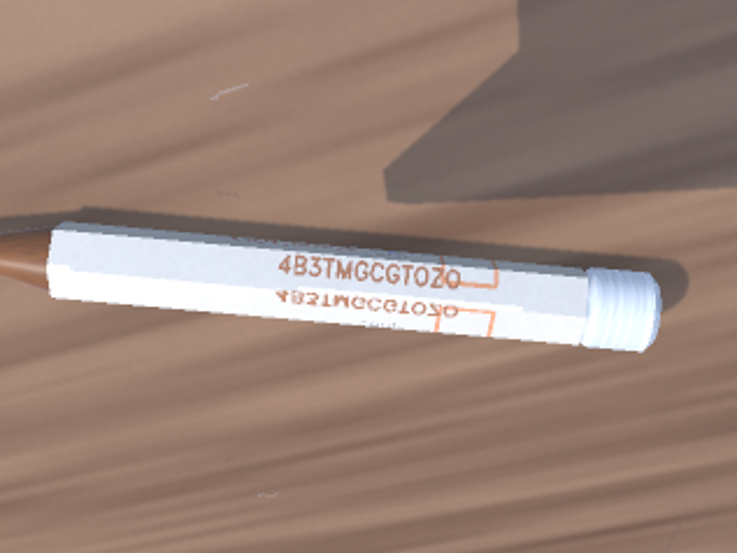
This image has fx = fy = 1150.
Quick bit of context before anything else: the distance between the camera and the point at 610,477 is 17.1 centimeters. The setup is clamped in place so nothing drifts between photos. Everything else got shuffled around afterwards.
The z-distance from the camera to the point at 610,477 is 17.1 centimeters.
